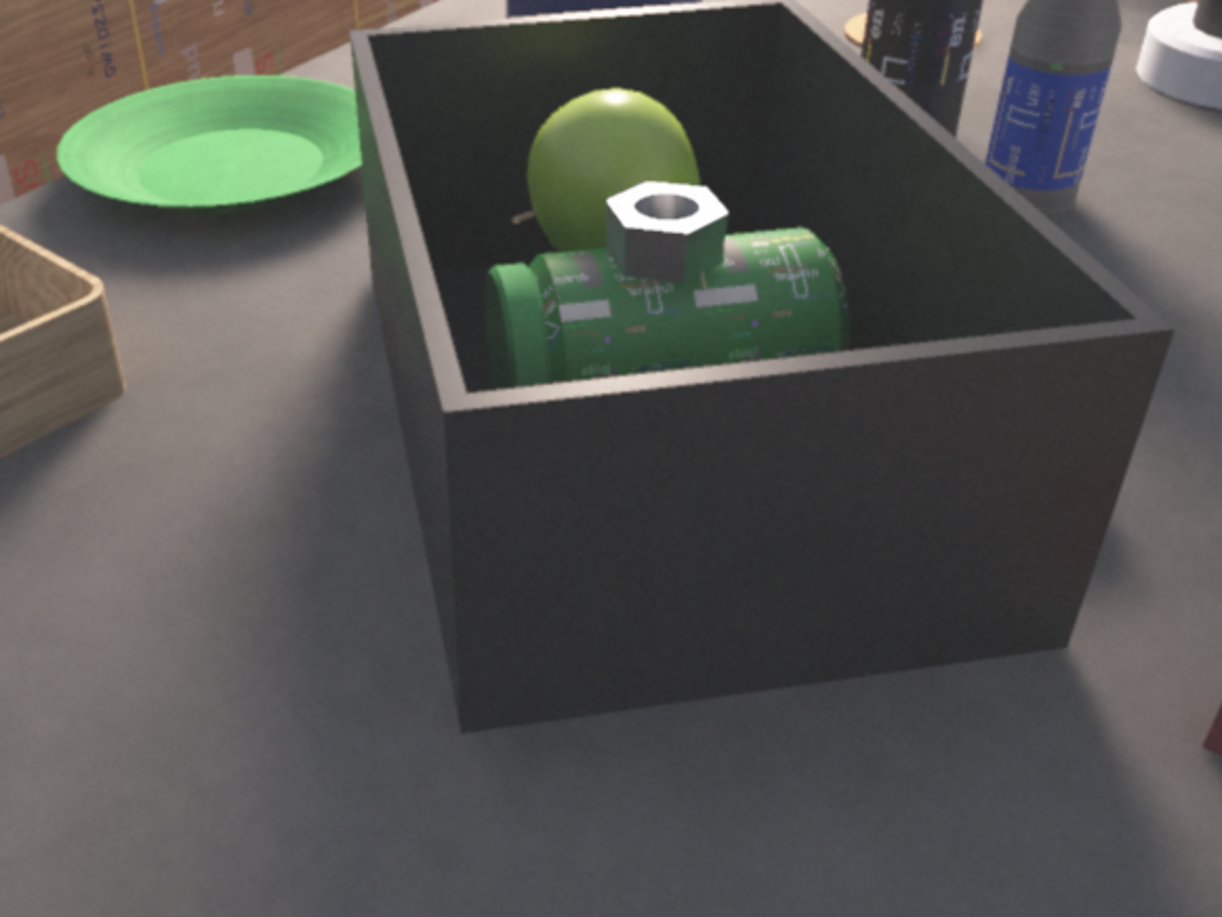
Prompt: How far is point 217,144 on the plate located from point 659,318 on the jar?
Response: About 15.3 in

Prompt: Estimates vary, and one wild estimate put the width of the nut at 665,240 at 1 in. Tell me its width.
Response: About 1.7 in

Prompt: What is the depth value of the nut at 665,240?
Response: About 18.3 in

